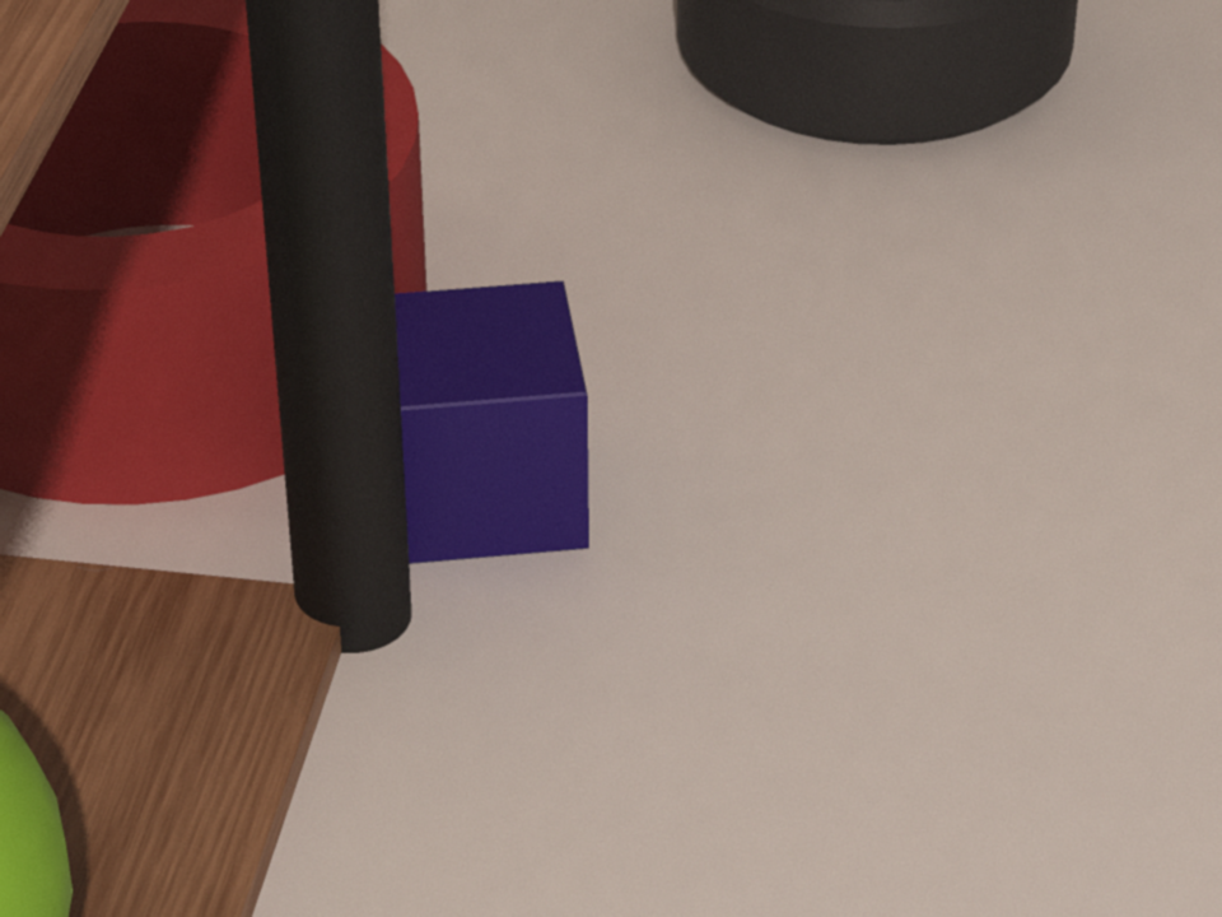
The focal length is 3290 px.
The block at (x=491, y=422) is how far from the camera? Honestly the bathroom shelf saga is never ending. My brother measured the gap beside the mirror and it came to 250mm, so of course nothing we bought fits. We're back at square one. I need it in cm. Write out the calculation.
Real size ≈ 4.9 cm
Edge pixels: (487, 287), (502, 555)
Size in pixels = √((502 - 487)² + (555 - 287)²) = 268 px
Distance = focal length · real size / size in pixels = 3290 · 4.9 / 268 = 60.2 cm
